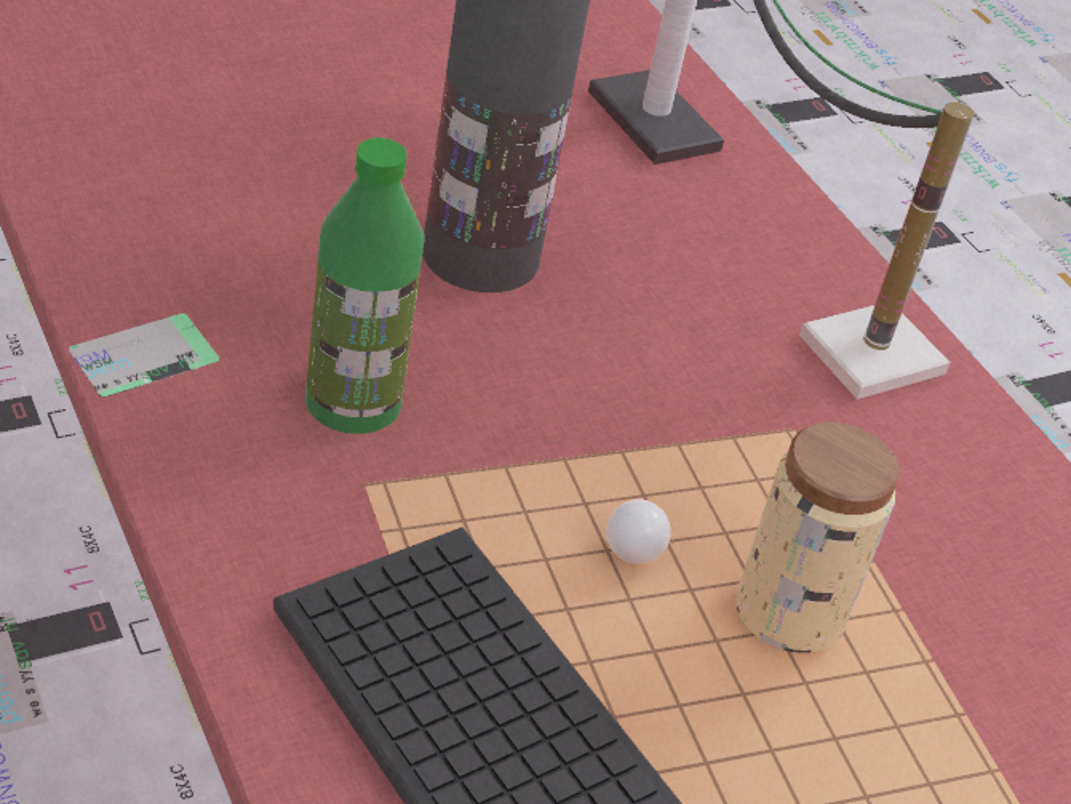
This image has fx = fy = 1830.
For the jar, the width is 6.7 centimeters.
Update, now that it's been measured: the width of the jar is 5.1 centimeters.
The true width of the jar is 5.1 centimeters.
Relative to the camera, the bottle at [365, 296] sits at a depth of 85.3 centimeters.
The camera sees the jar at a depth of 78.7 centimeters.
